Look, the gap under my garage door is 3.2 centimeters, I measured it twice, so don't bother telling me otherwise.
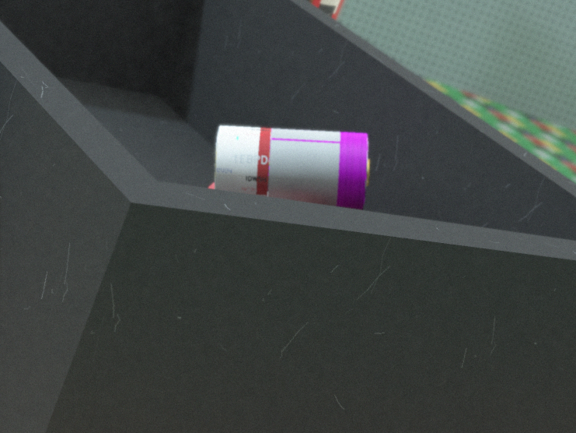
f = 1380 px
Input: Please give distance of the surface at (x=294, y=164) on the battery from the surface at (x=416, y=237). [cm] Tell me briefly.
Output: Close to 12.9 centimeters.
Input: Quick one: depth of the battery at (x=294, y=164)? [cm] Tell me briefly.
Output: Roughly 45.2 centimeters from the viewpoint.
